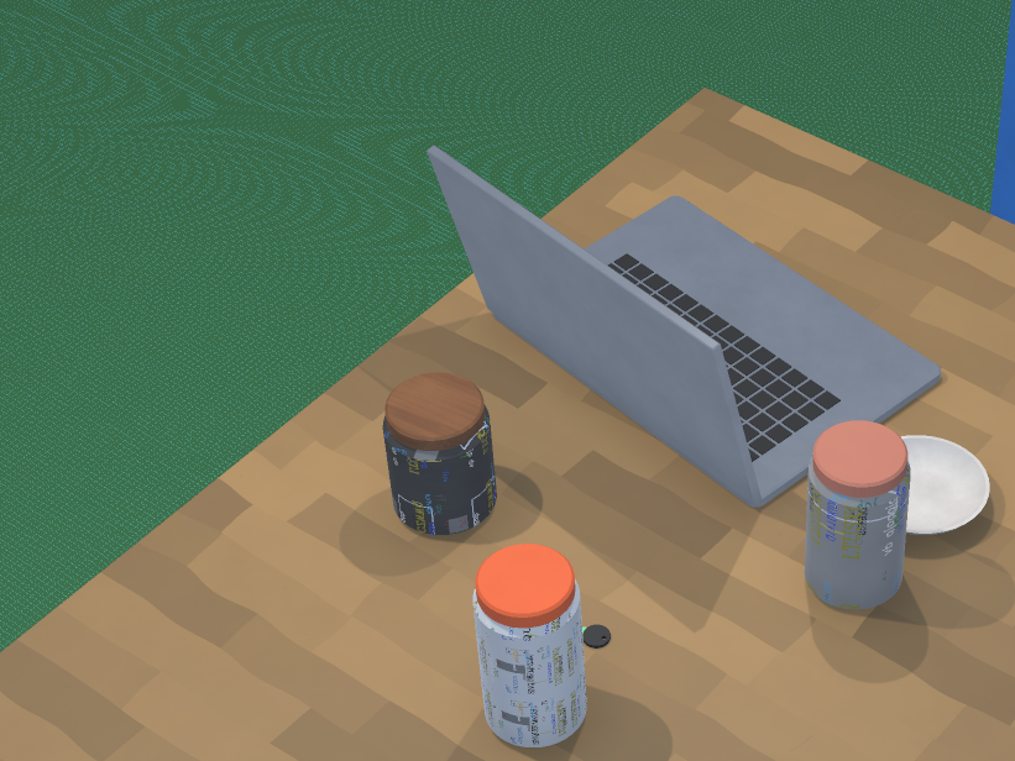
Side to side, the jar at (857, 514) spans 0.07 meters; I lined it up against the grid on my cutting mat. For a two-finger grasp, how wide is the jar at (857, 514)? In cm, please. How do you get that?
Actual size ≈ 7.0 cm, as given
So the width is 7.0 cm.
